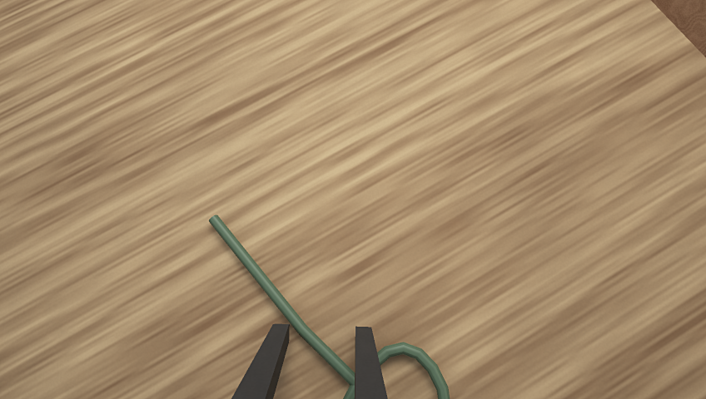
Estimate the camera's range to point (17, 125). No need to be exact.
21 centimetres.
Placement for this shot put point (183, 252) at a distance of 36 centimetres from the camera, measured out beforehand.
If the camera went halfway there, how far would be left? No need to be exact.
18 centimetres.
